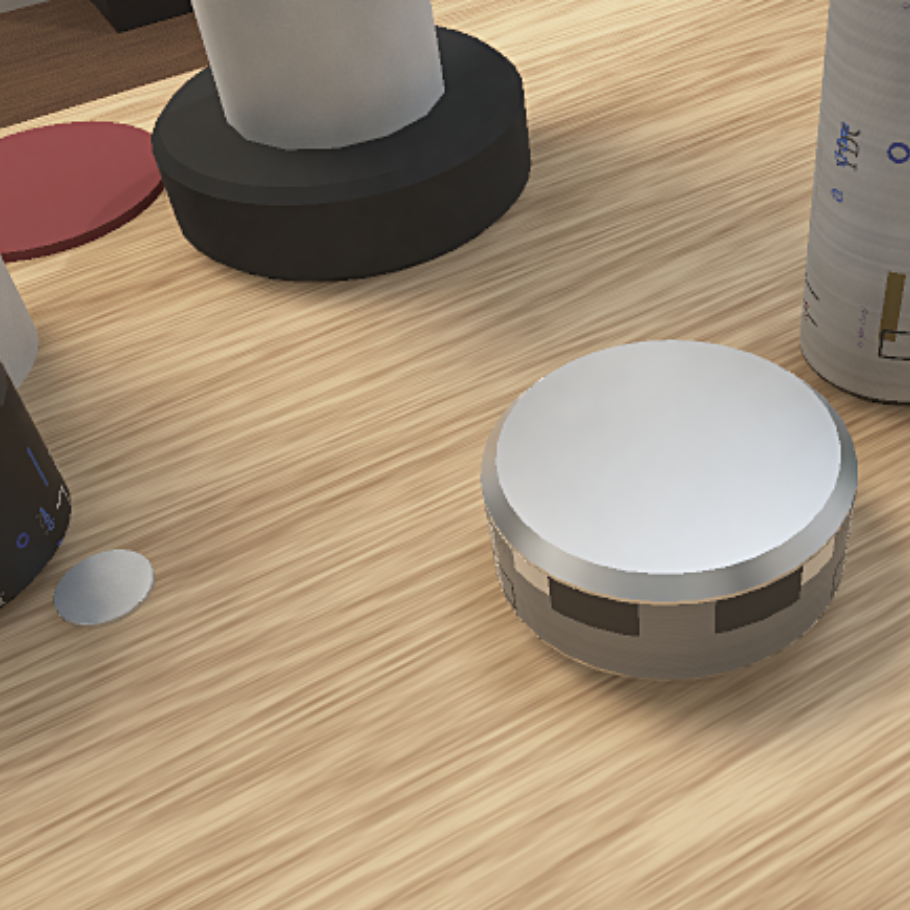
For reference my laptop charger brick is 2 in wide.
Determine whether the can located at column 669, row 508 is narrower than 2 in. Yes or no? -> No
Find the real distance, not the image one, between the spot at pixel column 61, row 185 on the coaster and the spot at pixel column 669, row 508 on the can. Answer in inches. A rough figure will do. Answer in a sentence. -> In the real scene, the spot at pixel column 61, row 185 on the coaster and the spot at pixel column 669, row 508 on the can are separated by 12 in, point to point.
